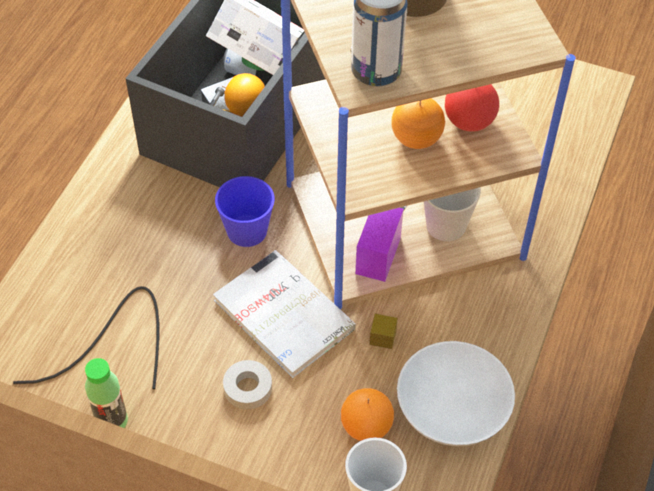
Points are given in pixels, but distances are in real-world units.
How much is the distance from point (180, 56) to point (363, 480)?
It comes to 0.73 m.
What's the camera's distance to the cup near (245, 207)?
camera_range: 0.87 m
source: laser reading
It's 0.87 m, as stated.
